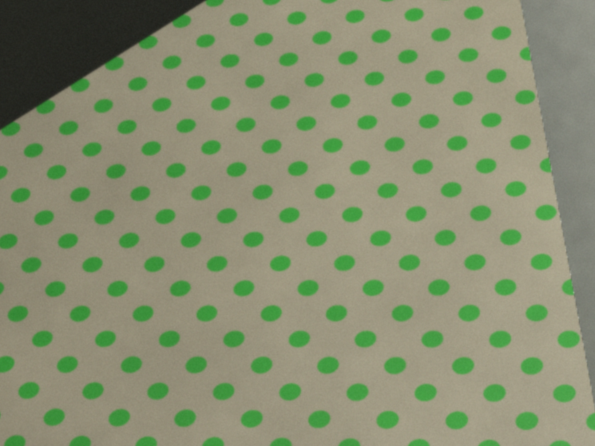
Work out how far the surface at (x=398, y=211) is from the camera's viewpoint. 101.5 centimetres
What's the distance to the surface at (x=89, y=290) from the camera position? 101.3 centimetres
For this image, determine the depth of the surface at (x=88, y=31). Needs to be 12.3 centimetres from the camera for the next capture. 108.8 centimetres
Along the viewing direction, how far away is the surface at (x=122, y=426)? 96.2 centimetres
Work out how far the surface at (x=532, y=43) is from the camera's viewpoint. 29.9 centimetres
